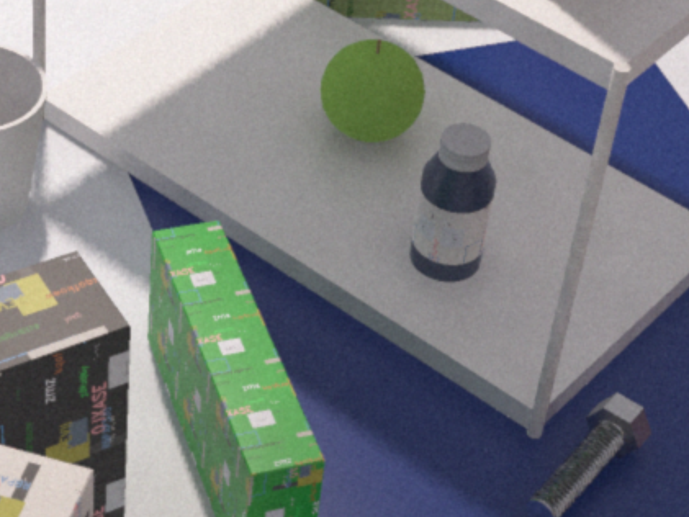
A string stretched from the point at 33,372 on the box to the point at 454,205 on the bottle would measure 0.33 meters.
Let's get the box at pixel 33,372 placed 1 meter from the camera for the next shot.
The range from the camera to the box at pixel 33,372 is 0.988 meters.
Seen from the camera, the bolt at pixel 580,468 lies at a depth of 1.153 meters.
